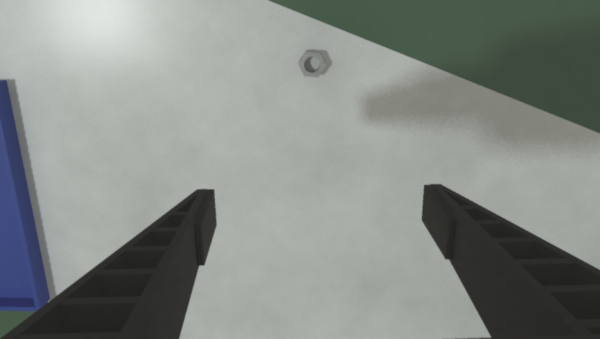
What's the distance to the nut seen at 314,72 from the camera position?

Around 271 mm.

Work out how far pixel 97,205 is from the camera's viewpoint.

Roughly 309 mm.

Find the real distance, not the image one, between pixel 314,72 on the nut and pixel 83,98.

Around 129 mm.

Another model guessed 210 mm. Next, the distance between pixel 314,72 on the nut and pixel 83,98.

About 129 mm.

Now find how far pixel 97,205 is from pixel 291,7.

That's roughly 162 mm.

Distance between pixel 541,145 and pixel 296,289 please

Straight line: 167 mm.

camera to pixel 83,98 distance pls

Somewhere near 286 mm.

